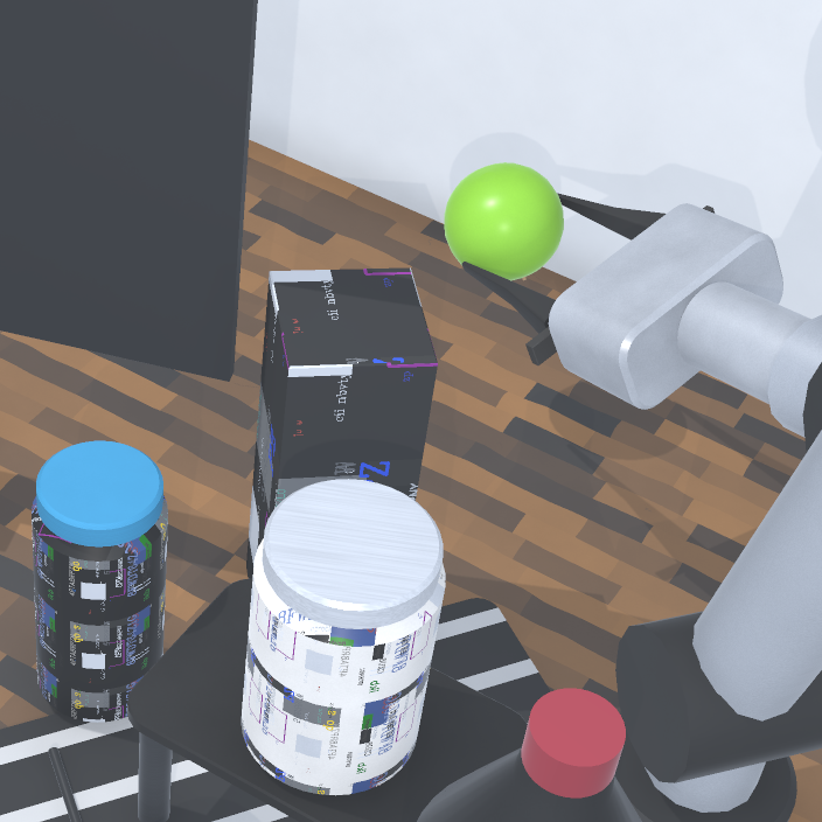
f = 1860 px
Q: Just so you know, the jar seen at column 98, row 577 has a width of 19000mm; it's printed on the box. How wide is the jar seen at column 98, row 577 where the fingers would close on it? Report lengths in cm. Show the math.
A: 19000mm can't be right, so I'll go by the picture.
Distance from the camera: about 87.6 cm
Edges: (34, 581), (165, 581)
Size in pixels = 165 - 34 = 131 px
True size = distance from the camera * size in pixels / focal length = 87.6 * 131 / 1860 = 6.2 cm
